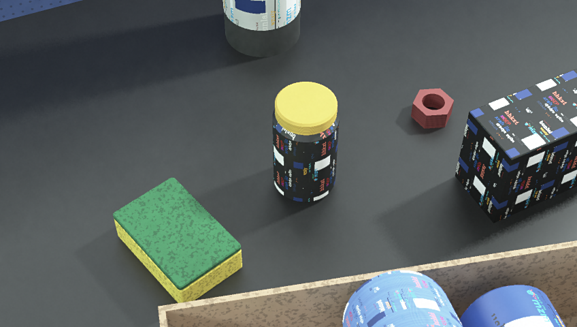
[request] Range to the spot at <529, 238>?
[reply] 86.7 cm
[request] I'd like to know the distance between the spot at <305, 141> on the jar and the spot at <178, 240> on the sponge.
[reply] 14.7 cm
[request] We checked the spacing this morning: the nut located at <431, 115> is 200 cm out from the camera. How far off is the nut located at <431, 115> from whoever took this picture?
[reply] 200 cm
